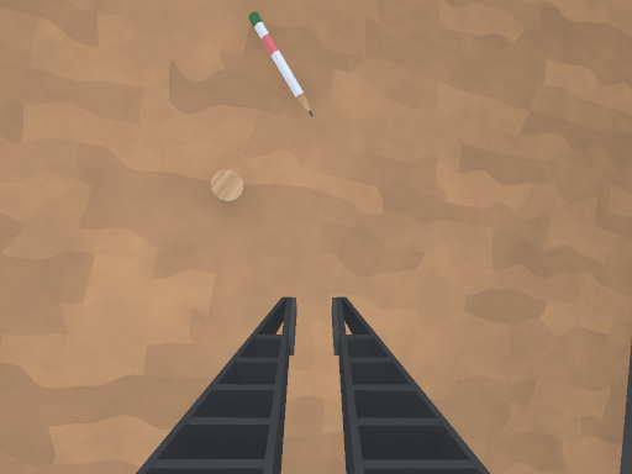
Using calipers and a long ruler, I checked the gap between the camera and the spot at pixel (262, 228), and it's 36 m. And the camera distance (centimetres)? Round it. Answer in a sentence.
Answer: That 36 m doesn't fit this picture. I'd estimate 36 centimeters.
